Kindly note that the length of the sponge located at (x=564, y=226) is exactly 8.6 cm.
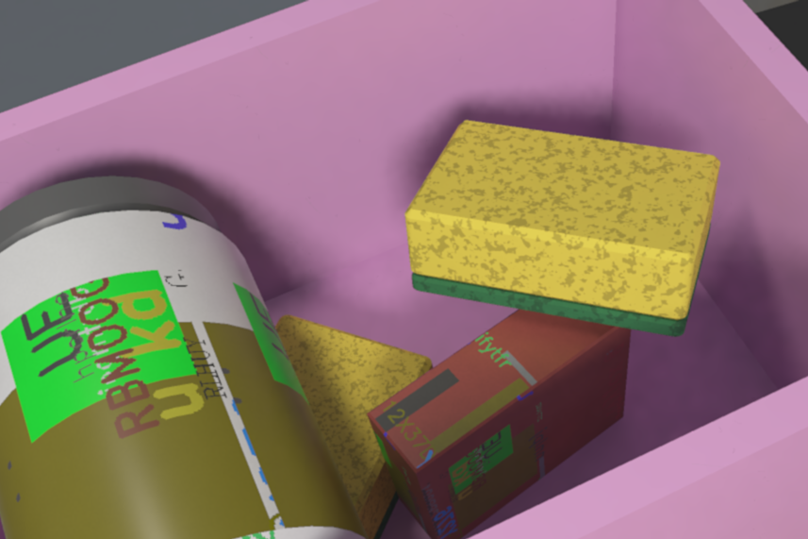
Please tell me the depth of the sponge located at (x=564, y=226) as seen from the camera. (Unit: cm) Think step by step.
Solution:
Physical size ≈ 8.6 cm (your figure)
Edge pixels: (415, 196), (705, 248)
Size in pixels = sqrt((705 - 415)^2 + (248 - 196)^2) = 295 px
Focal length ≈ 1000 px
Depth = focal length * physical size / size in pixels = 1000 * 8.6 / 295 = 29.2 cm
